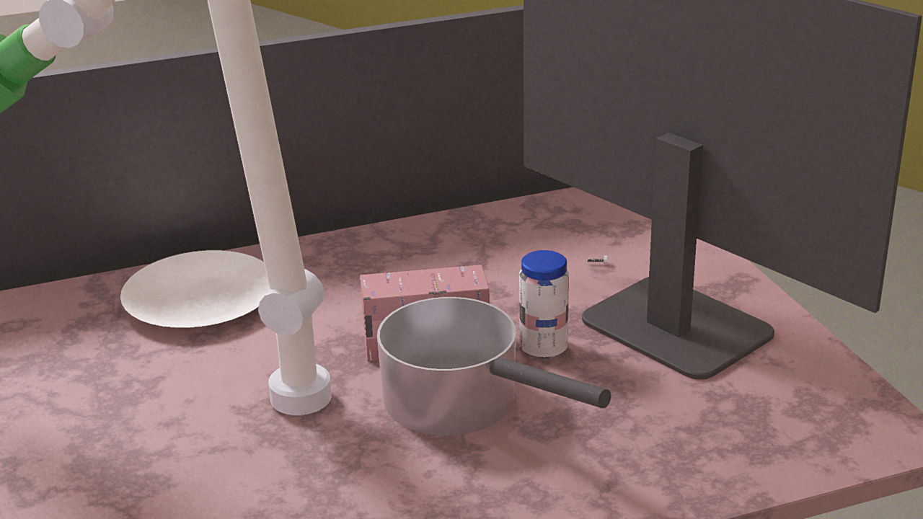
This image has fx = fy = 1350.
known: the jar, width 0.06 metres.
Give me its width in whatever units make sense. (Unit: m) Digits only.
0.06
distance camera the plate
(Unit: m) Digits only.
1.89
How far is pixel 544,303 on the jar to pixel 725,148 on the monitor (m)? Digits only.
0.29
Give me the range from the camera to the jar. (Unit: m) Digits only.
1.67
